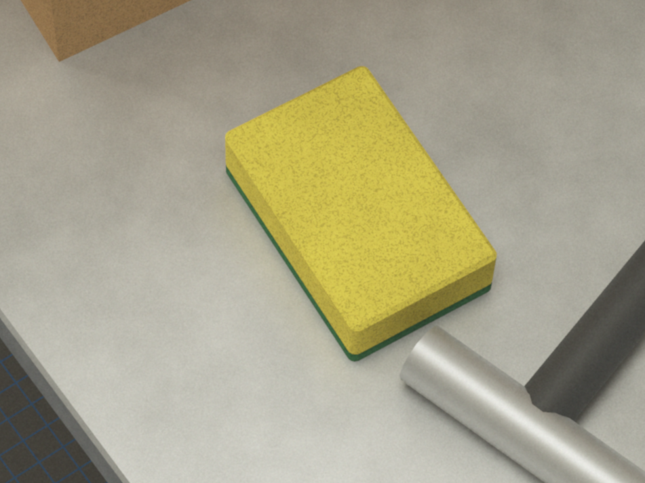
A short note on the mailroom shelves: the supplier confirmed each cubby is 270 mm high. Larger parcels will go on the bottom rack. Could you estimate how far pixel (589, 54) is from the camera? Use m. 1.164
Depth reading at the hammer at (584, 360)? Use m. 1.066
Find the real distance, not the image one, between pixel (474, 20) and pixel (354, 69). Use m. 0.077
